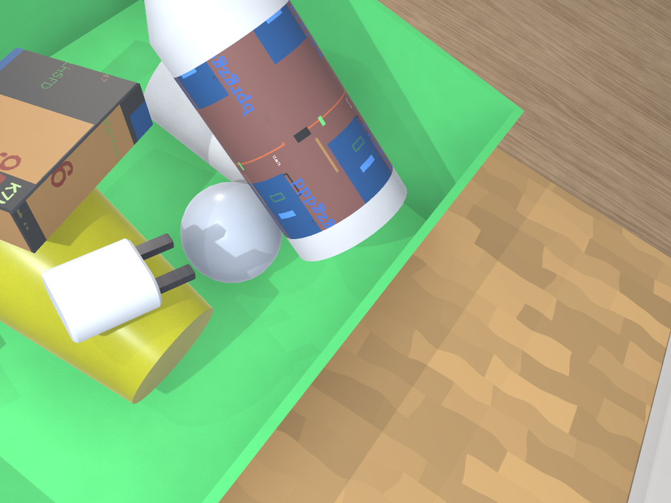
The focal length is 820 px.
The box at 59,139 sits 14 inches from the camera.
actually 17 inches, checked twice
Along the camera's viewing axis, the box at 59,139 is 17 inches out.
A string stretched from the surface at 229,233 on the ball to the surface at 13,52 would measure 7 inches.
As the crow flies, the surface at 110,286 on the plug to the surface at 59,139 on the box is 3 inches.
